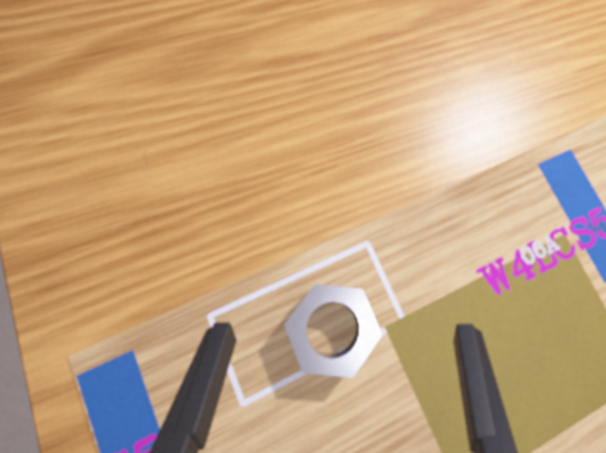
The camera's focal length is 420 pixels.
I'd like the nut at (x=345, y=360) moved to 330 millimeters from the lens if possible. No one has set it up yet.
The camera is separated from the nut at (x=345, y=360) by 196 millimeters.
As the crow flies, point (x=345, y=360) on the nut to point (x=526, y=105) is 182 millimeters.
